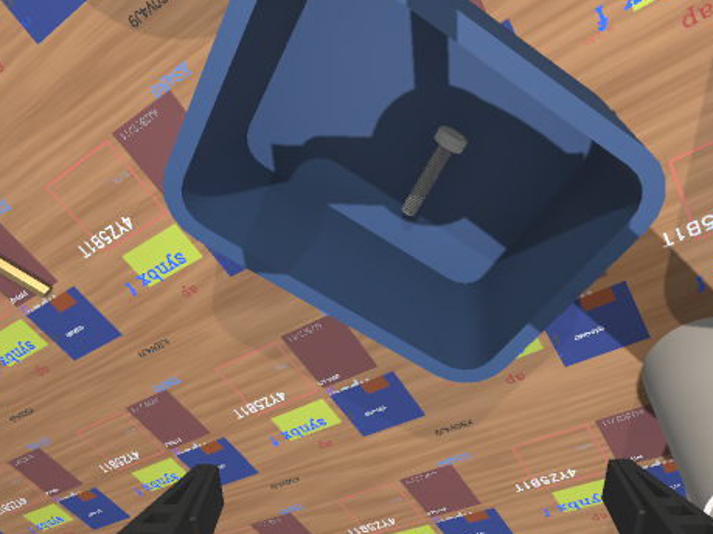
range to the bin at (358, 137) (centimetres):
27.7
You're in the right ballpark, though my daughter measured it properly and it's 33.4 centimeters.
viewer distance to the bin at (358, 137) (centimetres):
33.4
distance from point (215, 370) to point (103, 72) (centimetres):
23.7
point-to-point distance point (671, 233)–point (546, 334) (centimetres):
10.7
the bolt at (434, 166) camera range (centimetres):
32.1
